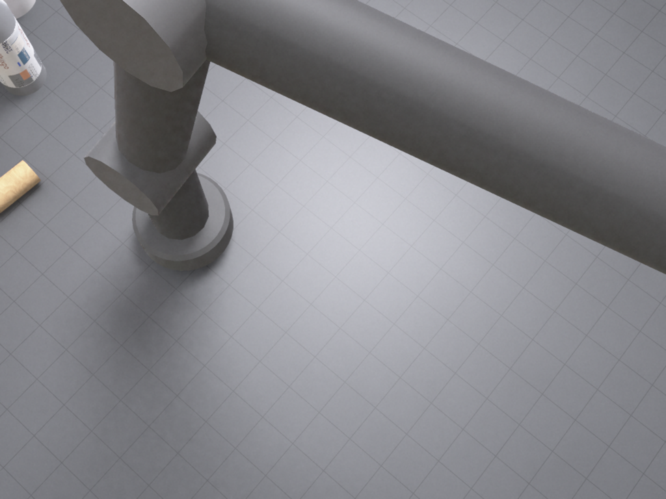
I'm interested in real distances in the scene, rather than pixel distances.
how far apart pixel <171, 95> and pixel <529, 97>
about 19 centimetres

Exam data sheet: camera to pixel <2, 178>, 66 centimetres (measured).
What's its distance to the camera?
66 centimetres

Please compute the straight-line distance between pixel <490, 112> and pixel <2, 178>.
about 49.8 centimetres

